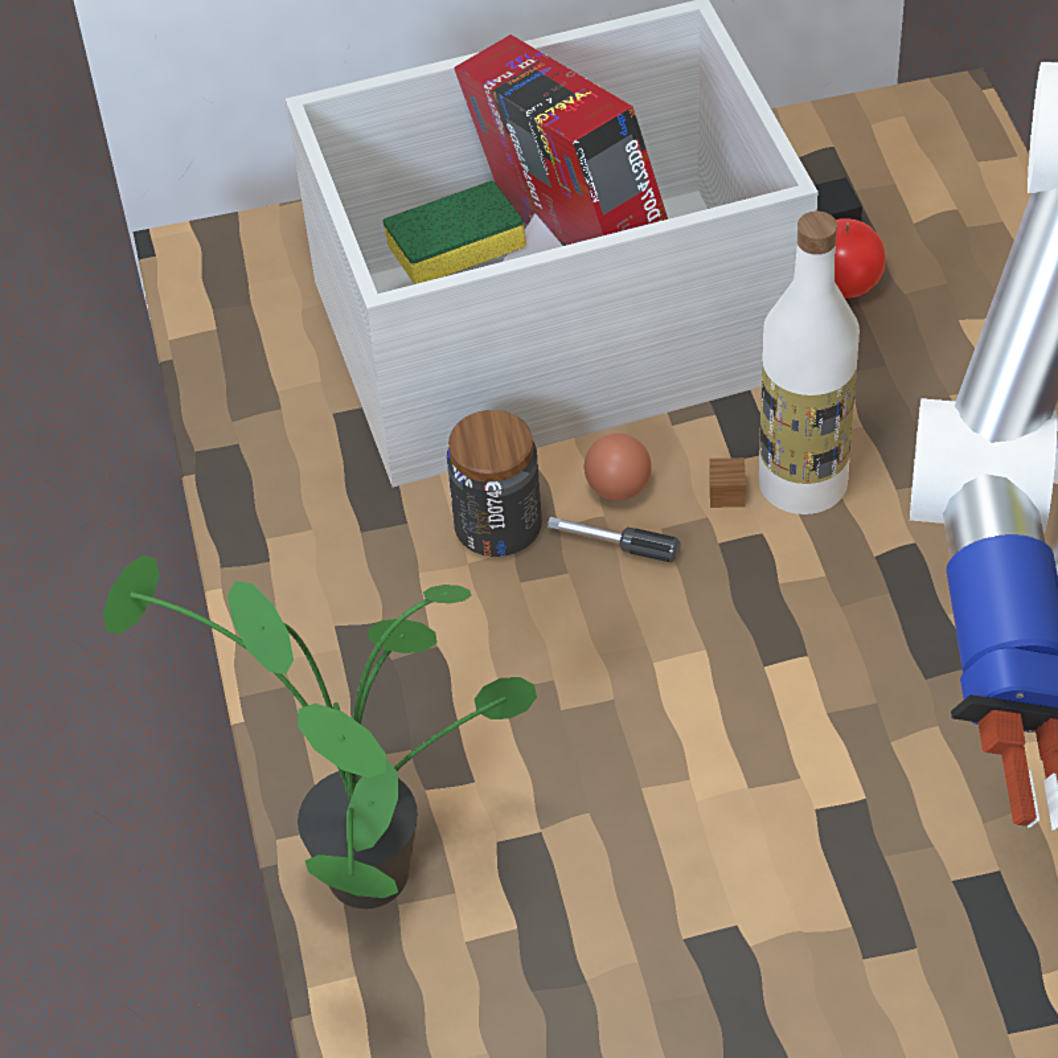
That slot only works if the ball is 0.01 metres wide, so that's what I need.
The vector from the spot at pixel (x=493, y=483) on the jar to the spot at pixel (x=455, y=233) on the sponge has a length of 0.25 metres.
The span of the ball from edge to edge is 0.05 metres.
